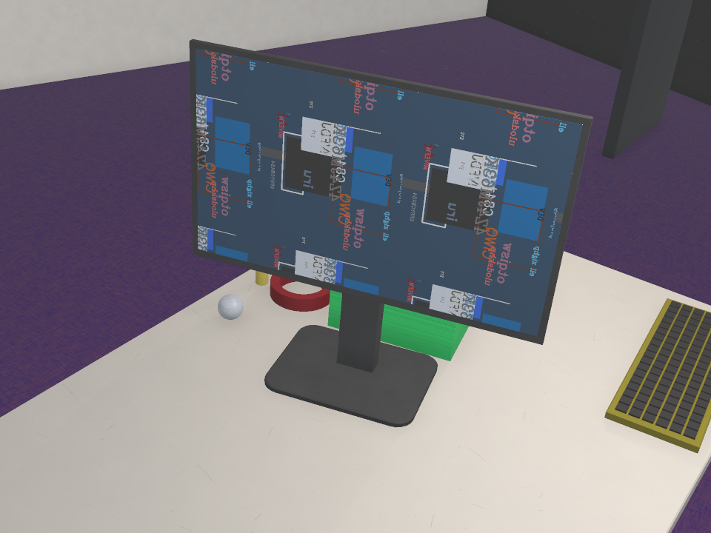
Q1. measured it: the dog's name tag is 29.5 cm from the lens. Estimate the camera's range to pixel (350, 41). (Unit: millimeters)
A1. 5296 mm from the camera.

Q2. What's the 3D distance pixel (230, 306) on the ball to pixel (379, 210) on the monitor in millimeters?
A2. Just about 341 mm.

